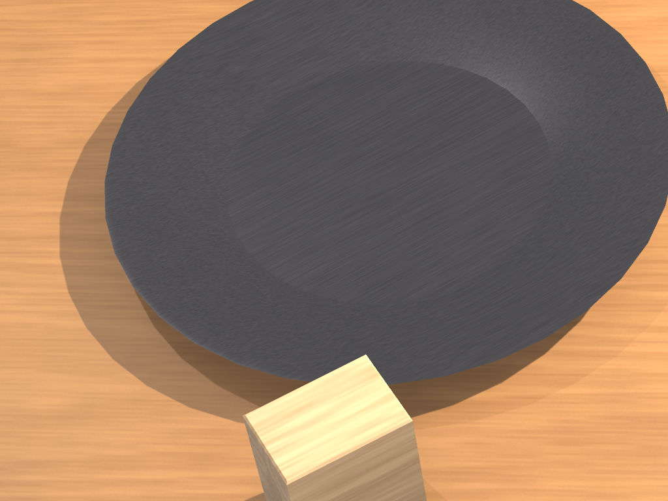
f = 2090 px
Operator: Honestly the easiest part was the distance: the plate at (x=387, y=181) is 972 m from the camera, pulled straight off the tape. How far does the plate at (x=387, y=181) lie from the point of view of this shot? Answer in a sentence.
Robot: 972 m can't be right. It looks like about 972mm.
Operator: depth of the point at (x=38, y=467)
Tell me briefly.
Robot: Roughly 896mm.
